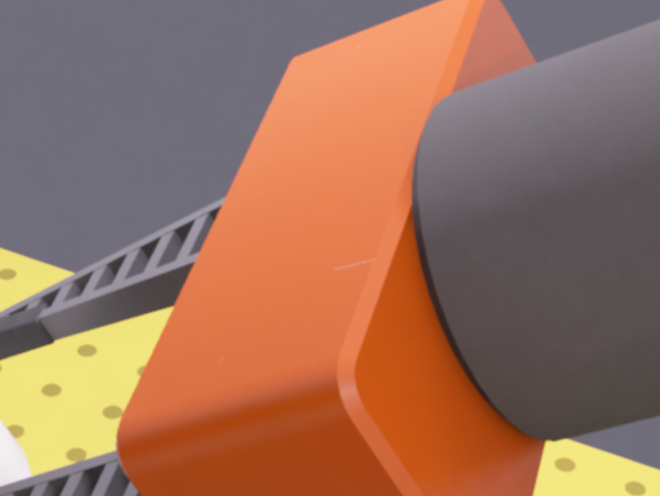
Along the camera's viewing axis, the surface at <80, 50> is 86 in out.
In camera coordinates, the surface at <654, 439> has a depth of 68 in.
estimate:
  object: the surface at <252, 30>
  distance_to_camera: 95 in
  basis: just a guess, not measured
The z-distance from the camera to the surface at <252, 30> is 88 in.
